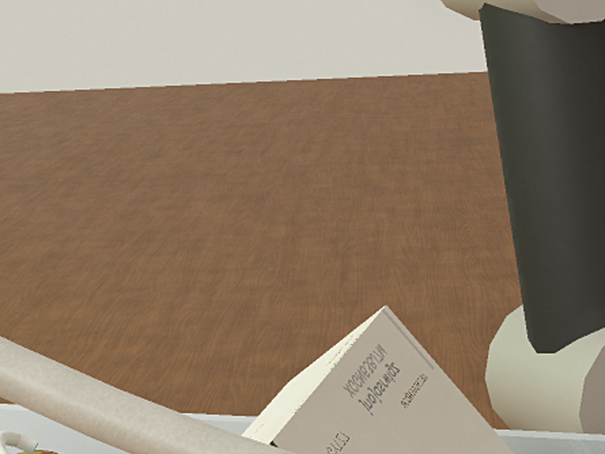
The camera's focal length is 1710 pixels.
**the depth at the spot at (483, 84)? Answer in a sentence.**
The spot at (483, 84) is at a depth of 479.1 centimeters.

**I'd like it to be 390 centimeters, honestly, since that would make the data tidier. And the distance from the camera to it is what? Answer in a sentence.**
In camera coordinates, the spot at (483, 84) has a depth of 479.1 centimeters.

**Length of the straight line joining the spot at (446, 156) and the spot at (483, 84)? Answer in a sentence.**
From the spot at (446, 156) to the spot at (483, 84) it is 156.1 centimeters.

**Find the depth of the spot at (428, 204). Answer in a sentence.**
The camera is separated from the spot at (428, 204) by 270 centimeters.

